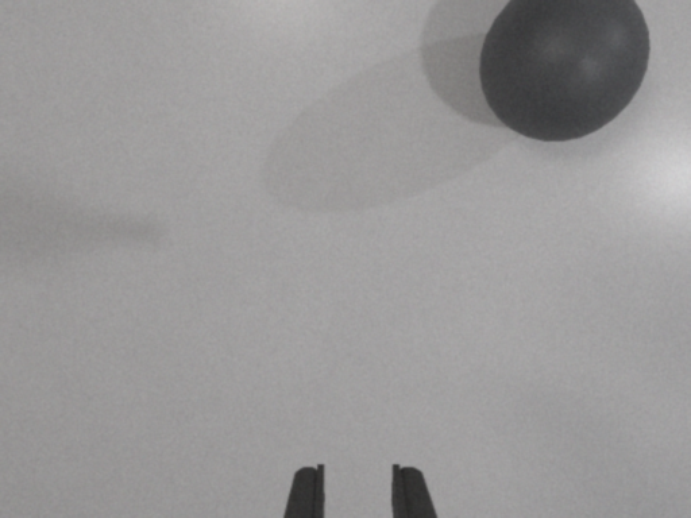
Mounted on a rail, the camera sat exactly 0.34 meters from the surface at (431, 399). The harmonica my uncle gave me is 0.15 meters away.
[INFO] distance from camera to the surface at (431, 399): 0.34 meters
